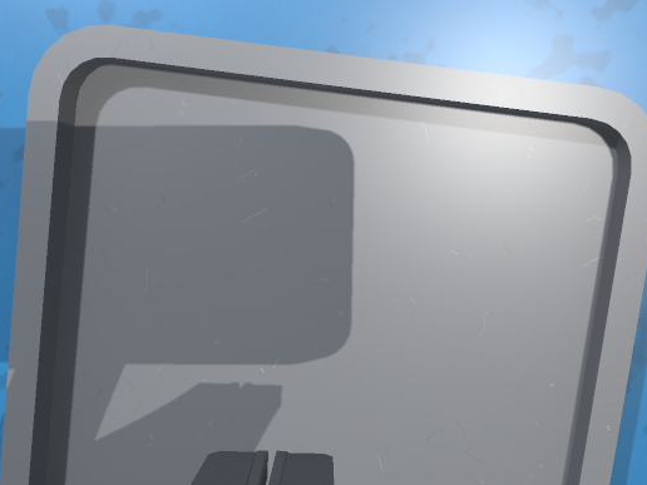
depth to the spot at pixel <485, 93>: 0.153 metres.
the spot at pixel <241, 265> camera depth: 0.17 metres.
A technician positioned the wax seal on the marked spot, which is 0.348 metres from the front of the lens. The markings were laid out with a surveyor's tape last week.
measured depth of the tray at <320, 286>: 0.169 metres.
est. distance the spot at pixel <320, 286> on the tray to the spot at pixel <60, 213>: 0.059 metres.
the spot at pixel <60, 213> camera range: 0.168 metres.
